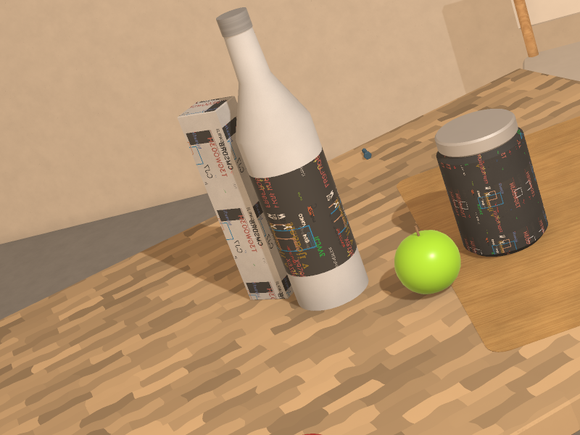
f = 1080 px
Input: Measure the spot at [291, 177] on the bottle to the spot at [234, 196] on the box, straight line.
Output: 3.6 in
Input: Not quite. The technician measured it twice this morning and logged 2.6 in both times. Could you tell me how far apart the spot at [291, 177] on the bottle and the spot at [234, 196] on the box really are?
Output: 2.6 in
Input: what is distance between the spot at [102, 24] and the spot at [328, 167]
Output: 86.8 in
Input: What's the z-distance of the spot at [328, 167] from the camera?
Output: 29.9 in
